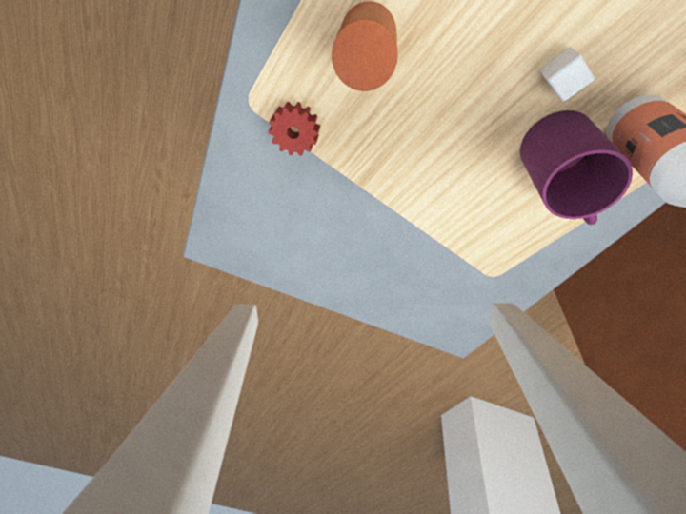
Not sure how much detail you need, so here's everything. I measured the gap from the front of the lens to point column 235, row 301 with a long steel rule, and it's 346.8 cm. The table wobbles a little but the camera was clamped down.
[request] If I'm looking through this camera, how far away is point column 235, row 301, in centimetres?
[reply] 346.8
